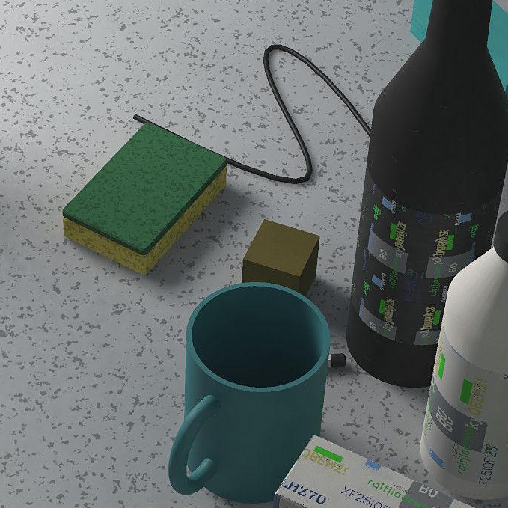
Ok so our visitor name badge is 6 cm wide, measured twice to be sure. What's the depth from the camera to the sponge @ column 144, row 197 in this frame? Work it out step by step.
Physical size ≈ 7.0 cm
Edges: (106, 163), (184, 231)
Apparent size = √((184 − 106)² + (231 − 163)²) = 103 px
Focal length ≈ 1870 px
Depth = focal length × physical size / apparent size = 1870 × 7.0 / 103 = 127.1 cm
